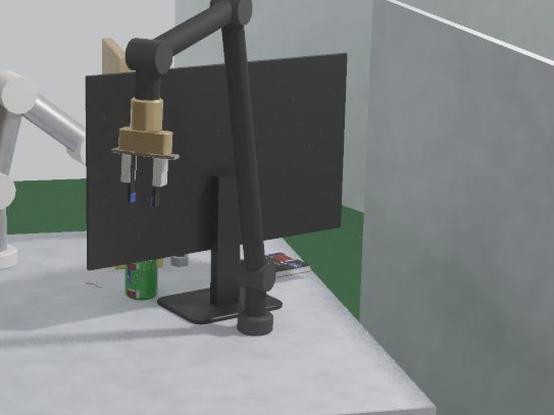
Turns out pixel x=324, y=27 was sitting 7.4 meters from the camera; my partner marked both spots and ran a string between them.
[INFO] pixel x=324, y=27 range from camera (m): 7.4
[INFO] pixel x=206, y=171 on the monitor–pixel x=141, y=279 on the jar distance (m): 0.3
